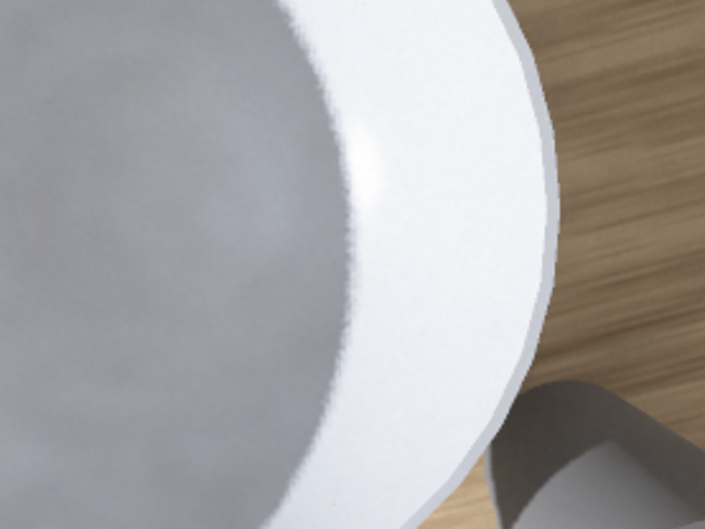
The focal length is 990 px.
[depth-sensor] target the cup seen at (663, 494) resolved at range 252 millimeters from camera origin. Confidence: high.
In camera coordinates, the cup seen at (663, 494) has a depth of 252 millimeters.
